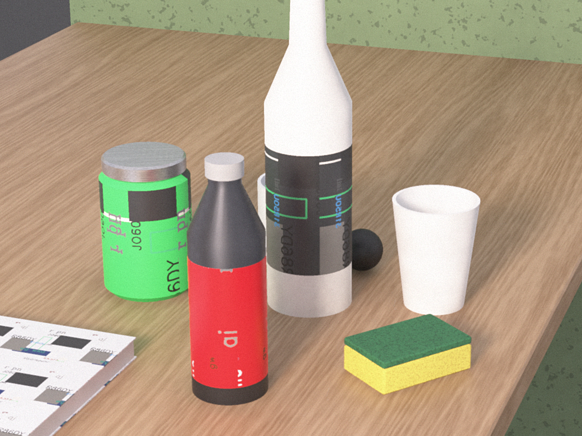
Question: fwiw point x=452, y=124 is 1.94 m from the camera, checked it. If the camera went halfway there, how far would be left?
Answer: 0.97 m

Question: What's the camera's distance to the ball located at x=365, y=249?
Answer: around 1.5 m

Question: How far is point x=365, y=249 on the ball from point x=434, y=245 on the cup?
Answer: around 0.12 m

